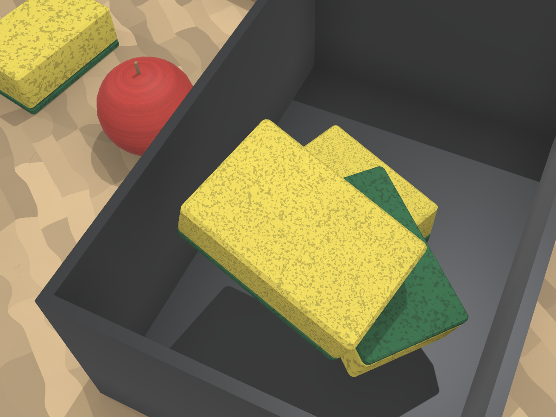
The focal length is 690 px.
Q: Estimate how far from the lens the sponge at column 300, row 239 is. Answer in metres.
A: about 0.328 meters
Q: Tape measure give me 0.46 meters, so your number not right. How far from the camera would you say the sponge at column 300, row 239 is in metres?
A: 0.46 meters
